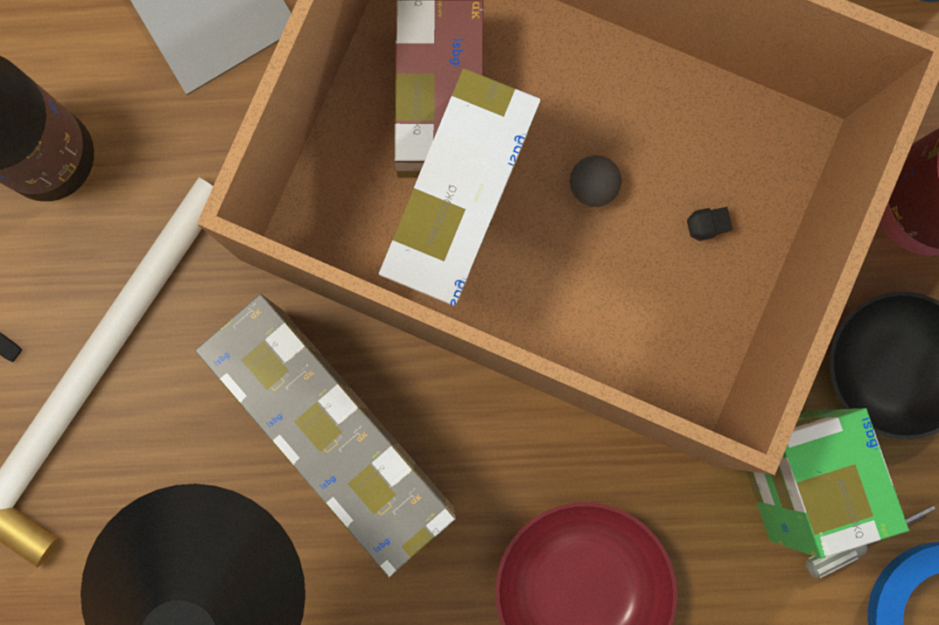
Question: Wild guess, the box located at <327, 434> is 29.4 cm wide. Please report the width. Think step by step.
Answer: Distance from the camera ≈ 103.0 cm
Edge pixels: (291, 463), (362, 402)
Size in the image = √((362 − 291)² + (463 − 402)²) = 94 px
Focal length ≈ 1520 px
Actual size = distance from the camera × size in the image ÷ focal length = 103.0 × 94 ÷ 1520 = 6.4 cm
